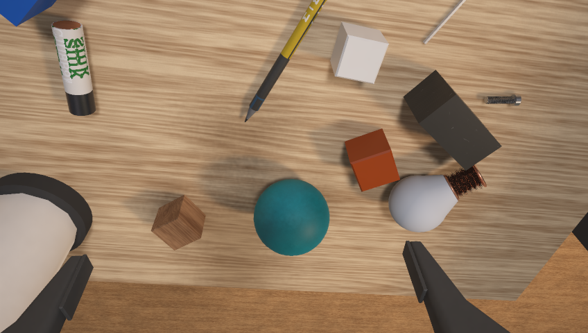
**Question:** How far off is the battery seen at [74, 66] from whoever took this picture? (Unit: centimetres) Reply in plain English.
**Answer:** Seen from the camera, the battery seen at [74, 66] lies at a depth of 26.4 cm.

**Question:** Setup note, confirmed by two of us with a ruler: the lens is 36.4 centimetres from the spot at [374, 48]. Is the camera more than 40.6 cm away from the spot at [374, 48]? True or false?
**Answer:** false

